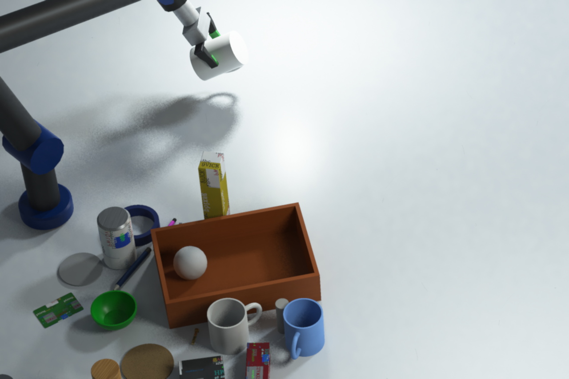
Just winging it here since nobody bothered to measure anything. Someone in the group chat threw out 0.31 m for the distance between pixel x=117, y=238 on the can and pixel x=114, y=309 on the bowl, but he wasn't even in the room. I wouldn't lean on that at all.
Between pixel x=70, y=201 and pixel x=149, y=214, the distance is 0.17 m.
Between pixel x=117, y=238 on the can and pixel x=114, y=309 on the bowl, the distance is 0.14 m.
